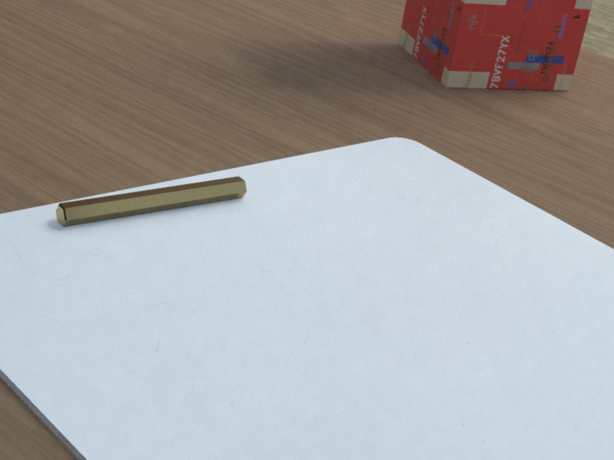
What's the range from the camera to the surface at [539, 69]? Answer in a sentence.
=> The range from the camera to the surface at [539, 69] is 66.8 centimeters.
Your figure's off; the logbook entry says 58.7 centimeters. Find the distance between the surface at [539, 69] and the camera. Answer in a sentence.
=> Measured from the camera, the surface at [539, 69] is 58.7 centimeters away.
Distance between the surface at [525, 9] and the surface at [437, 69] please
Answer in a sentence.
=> The 3D distance between the surface at [525, 9] and the surface at [437, 69] comes to 4.7 centimeters.
